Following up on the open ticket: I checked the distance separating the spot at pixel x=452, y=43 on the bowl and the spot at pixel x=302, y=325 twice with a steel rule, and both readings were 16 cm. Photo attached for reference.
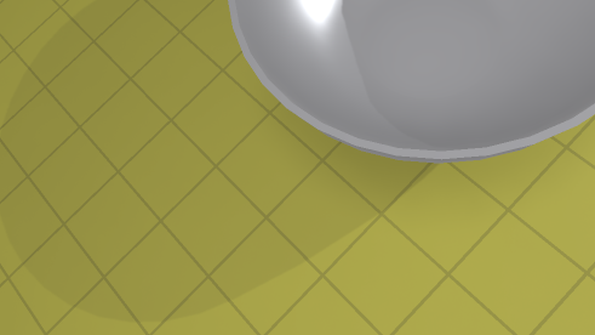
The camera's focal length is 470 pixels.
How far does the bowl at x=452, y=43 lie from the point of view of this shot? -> 24.4 cm
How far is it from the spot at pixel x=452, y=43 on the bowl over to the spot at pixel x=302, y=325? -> 16 cm
